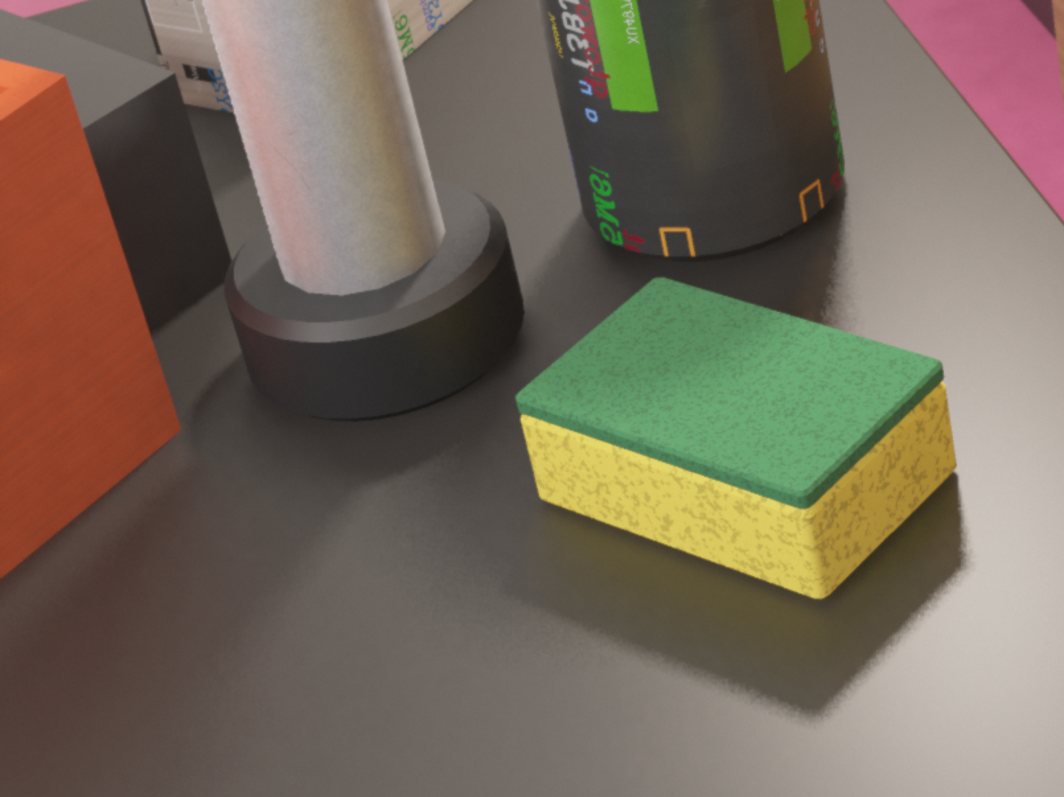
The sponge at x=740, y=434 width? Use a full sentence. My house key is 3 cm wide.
The span of the sponge at x=740, y=434 from edge to edge is 7 cm.
